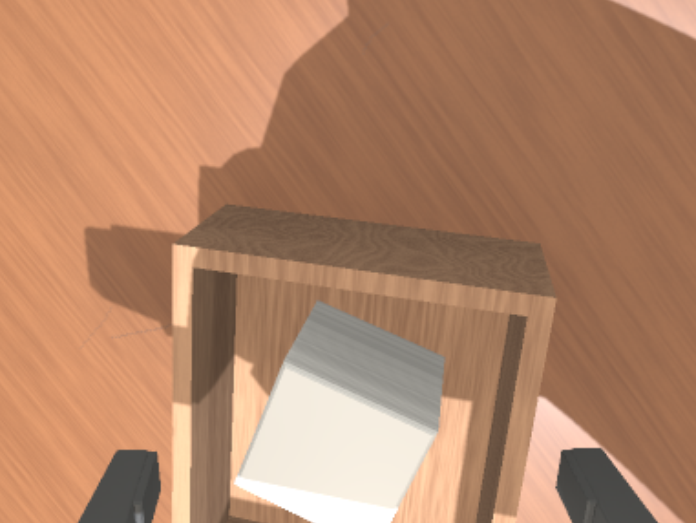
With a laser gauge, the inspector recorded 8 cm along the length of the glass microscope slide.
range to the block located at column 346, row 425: 14 cm
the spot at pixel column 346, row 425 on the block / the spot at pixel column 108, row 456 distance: 9 cm
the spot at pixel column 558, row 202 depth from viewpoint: 15 cm
